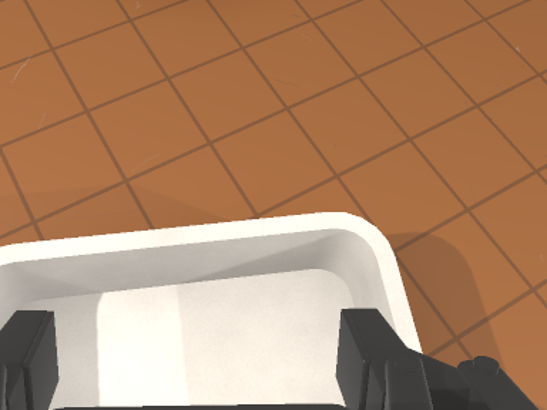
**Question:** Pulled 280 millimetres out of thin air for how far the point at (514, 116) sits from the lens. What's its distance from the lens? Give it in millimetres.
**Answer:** 338

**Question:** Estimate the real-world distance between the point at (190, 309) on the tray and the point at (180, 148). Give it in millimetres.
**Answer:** 83

